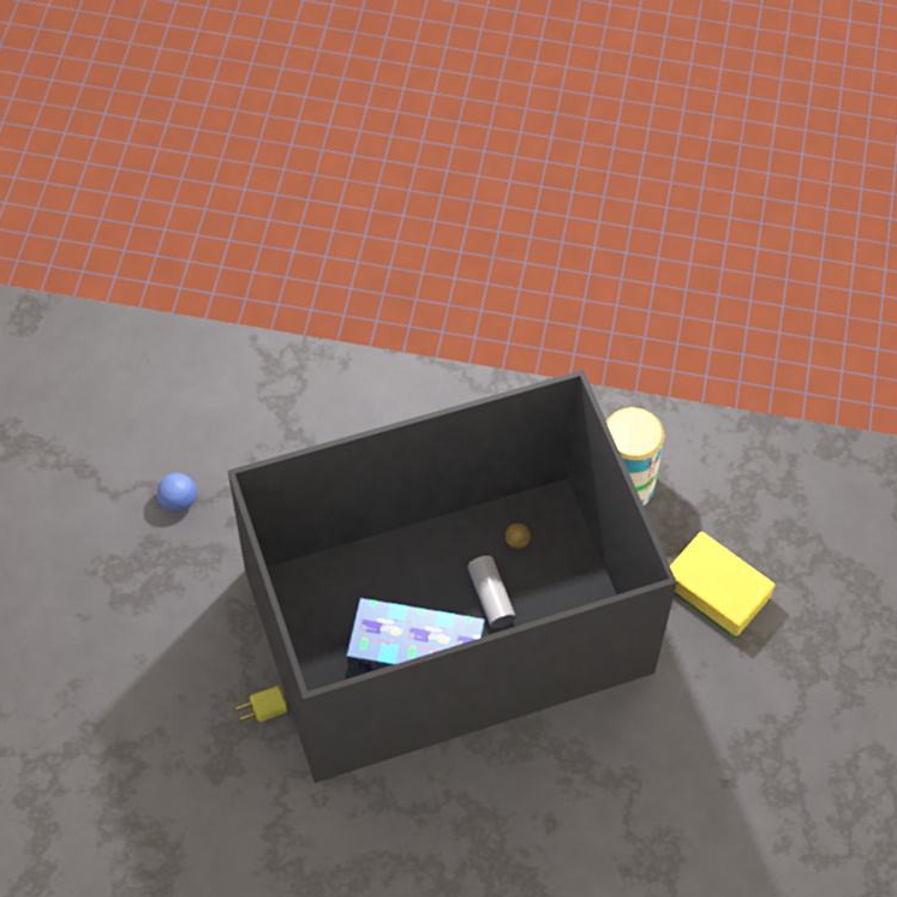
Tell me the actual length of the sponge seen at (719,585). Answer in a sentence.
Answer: The span of the sponge seen at (719,585) along its longest direction is 0.1m.
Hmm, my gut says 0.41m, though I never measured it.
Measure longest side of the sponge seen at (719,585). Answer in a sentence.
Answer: The true length of the sponge seen at (719,585), not its pixel size, is 0.1m.
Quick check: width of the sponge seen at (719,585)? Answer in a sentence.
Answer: Width-wise, the sponge seen at (719,585) comes in at 0.07m.
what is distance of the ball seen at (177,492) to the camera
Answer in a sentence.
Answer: The distance from the camera to the ball seen at (177,492) is 2.17m.
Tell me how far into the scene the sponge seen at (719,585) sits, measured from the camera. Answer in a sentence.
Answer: In camera coordinates, the sponge seen at (719,585) has a depth of 2.16m.
